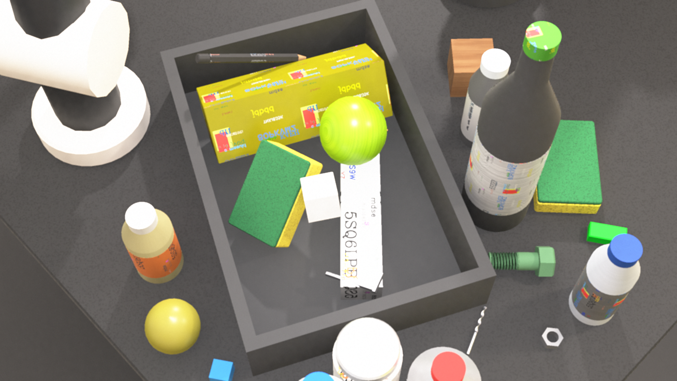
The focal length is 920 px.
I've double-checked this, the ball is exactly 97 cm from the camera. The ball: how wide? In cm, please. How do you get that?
Depth ≈ 97.0 cm (your figure)
Edges: (147, 339), (197, 314)
Size in the image = √((197 - 147)² + (339 - 314)²) = 56 px
Physical size = depth × size in the image / focal length = 97.0 × 56 / 920 = 5.9 cm
